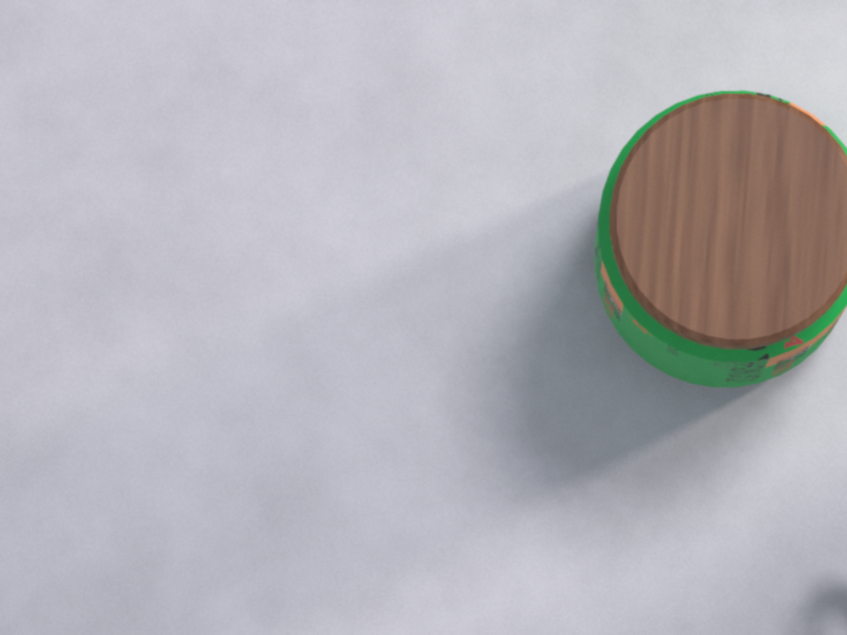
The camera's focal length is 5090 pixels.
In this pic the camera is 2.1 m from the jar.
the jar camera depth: 2.1 m
